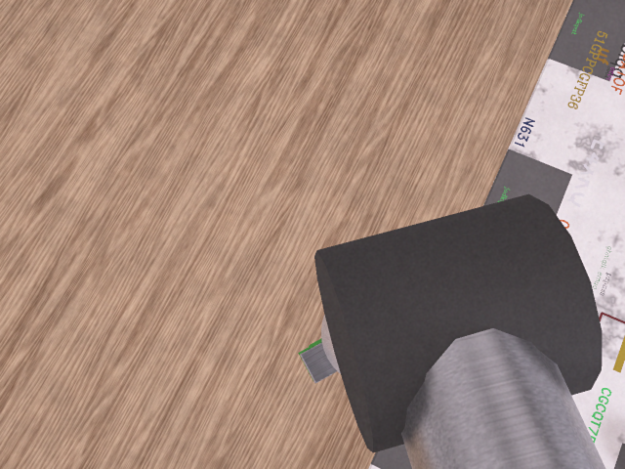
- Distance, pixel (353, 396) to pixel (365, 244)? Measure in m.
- 0.061 metres
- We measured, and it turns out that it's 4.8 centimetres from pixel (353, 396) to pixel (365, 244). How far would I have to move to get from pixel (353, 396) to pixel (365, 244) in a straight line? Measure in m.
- 0.048 metres
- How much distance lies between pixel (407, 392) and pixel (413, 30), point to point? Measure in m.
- 1.466 metres
